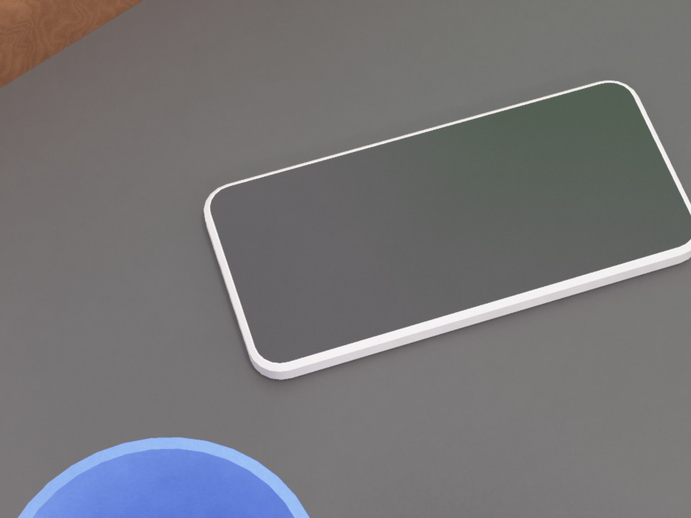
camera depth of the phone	61.2 cm
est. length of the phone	14.6 cm
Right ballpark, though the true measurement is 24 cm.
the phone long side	24 cm
